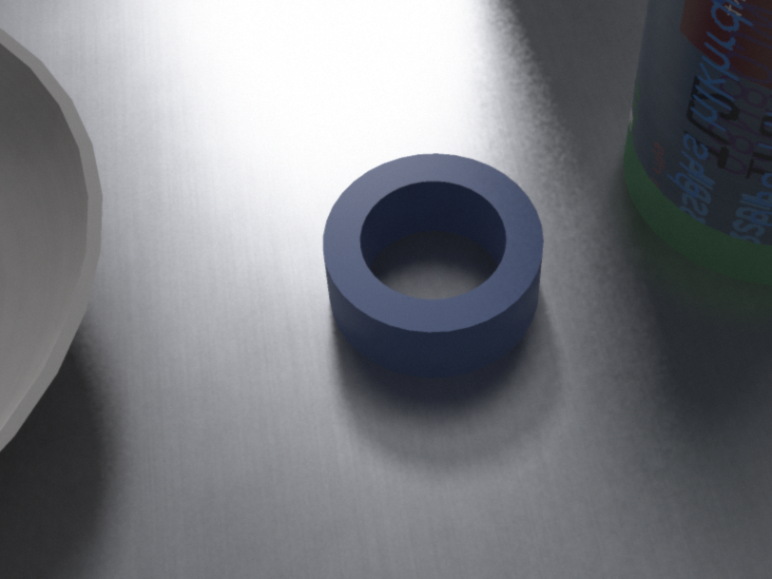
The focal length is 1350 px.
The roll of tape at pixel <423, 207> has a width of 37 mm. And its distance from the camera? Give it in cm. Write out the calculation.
True size ≈ 3.7 cm (your figure)
Edge pixels: (325, 265), (541, 265)
Apparent size = 541 − 325 = 216 px
Depth = focal length × true size ÷ apparent size = 1350 × 3.7 ÷ 216 = 23.1 cm
